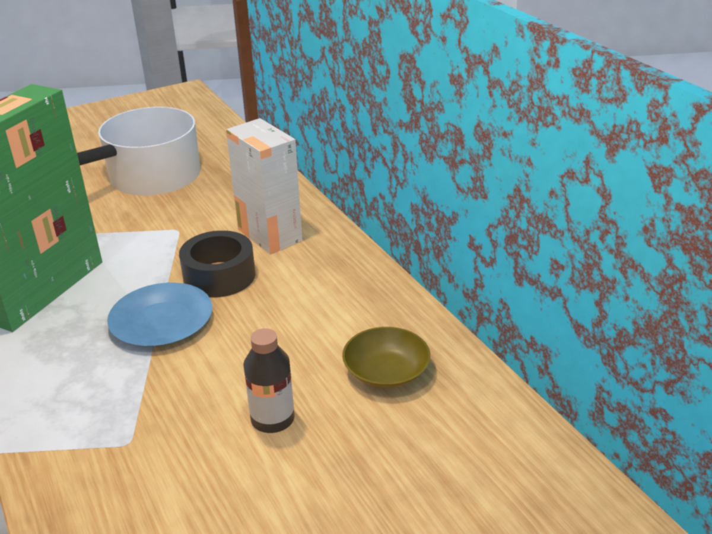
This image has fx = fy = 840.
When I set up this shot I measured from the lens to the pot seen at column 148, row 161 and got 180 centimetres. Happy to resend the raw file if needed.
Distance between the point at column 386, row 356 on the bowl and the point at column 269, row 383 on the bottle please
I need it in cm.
Straight line: 25.3 centimetres.

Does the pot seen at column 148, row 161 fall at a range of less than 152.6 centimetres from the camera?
no

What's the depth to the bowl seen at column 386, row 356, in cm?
137.5 centimetres from the camera.

